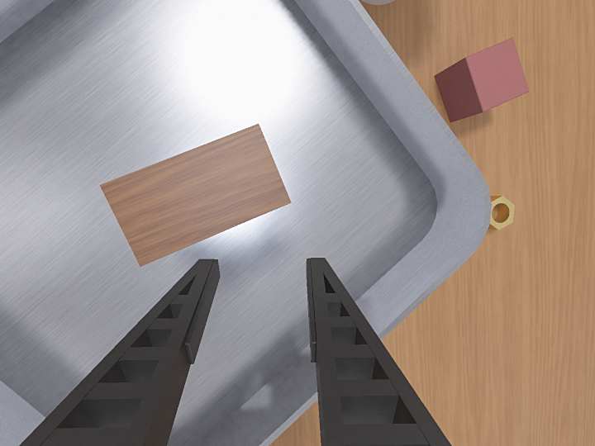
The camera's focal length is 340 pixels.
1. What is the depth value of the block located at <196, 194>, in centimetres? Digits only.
16.5
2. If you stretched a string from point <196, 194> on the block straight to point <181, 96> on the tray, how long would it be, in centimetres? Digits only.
6.2
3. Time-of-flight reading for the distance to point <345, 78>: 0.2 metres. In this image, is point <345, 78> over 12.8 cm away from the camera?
yes
